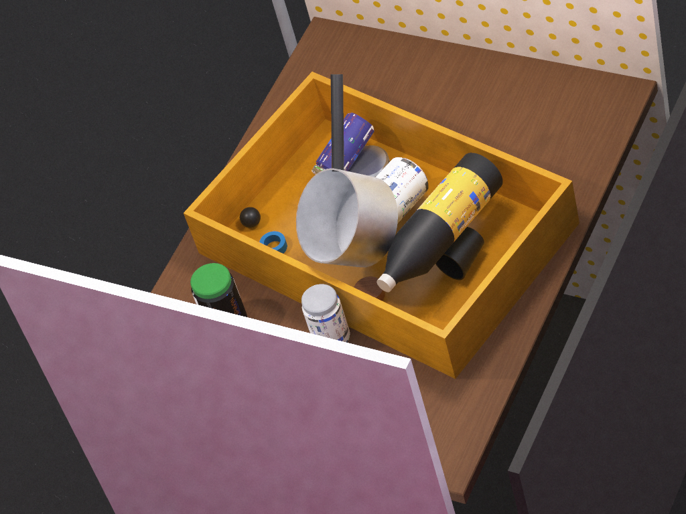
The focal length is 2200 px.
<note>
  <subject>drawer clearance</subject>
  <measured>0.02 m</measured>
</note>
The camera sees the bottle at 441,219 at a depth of 3.91 m.
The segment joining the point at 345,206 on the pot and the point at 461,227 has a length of 0.22 m.
